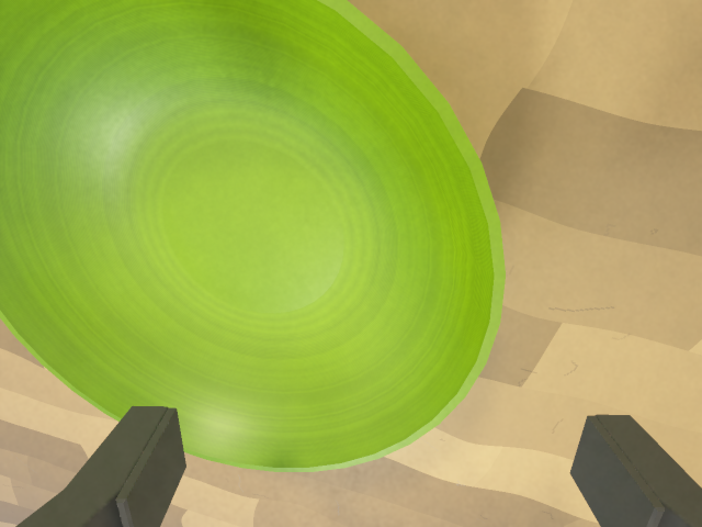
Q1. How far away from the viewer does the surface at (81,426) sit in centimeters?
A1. The surface at (81,426) sits about 26.9cm away.

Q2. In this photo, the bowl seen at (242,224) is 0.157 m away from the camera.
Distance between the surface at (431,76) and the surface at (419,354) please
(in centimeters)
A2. I get 9cm.

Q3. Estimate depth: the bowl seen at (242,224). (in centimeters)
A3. 15.7cm, going by the figure you gave.

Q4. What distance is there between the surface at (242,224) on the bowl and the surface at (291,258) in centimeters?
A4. 2.2cm

